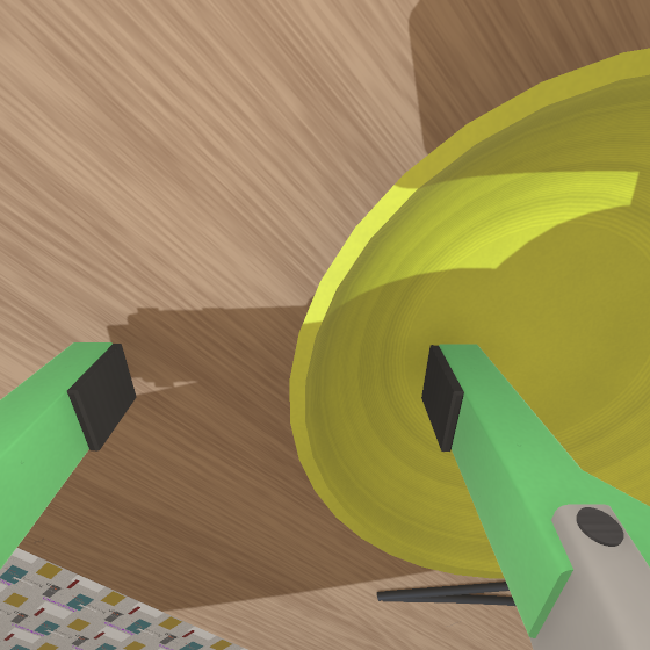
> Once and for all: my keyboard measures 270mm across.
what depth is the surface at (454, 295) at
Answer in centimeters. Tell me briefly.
The surface at (454, 295) has a depth from the camera of 8.6 cm.
